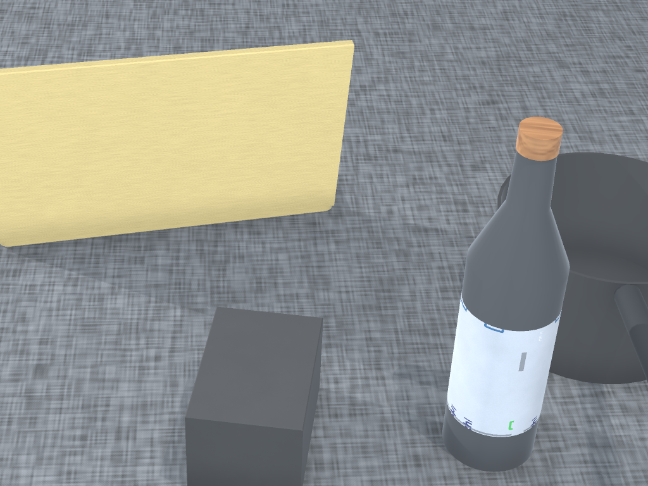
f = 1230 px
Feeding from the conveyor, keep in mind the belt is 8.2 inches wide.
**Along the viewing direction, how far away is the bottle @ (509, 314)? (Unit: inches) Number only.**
35.3

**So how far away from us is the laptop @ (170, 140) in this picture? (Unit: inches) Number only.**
45.4

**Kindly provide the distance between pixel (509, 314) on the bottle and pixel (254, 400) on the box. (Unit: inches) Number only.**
8

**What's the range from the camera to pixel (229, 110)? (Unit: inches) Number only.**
44.9

